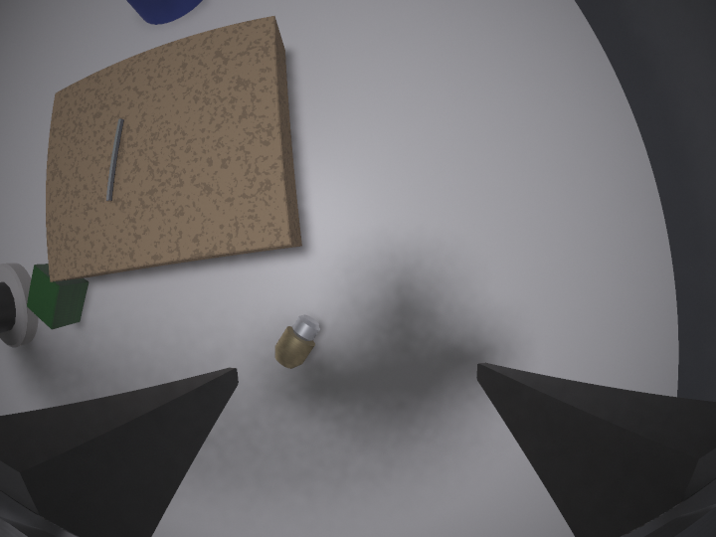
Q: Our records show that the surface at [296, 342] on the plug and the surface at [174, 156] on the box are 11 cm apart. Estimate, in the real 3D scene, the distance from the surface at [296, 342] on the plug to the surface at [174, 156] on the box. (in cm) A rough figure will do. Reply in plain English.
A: 11 cm
